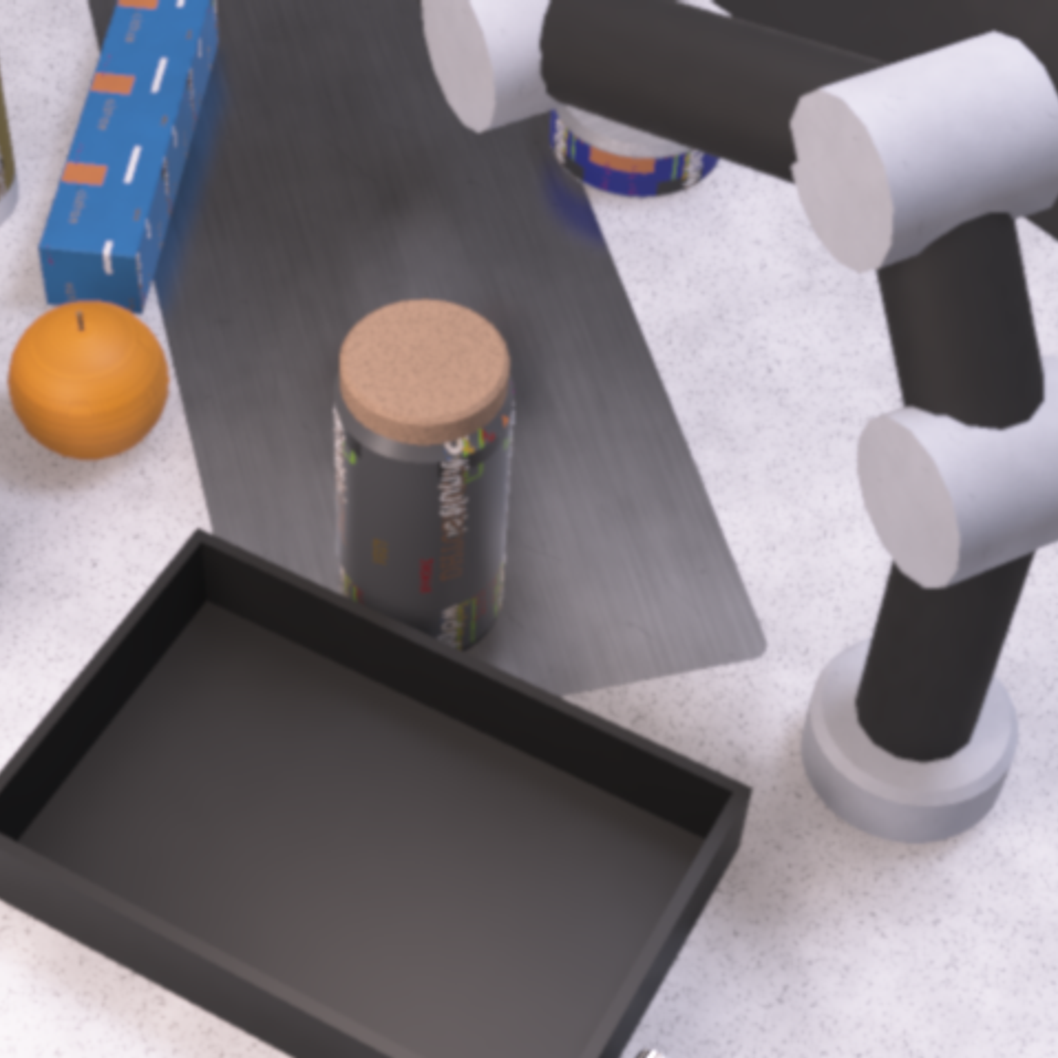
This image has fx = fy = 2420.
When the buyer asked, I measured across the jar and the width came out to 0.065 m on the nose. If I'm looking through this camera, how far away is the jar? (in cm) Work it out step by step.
True size ≈ 6.5 cm (given)
Opposite edges: (336, 475), (509, 475)
Size in pixels = 509 − 336 = 173 px
Distance from the camera = focal length × true size ÷ size in pixels = 2420 × 6.5 ÷ 173 = 90.9 cm
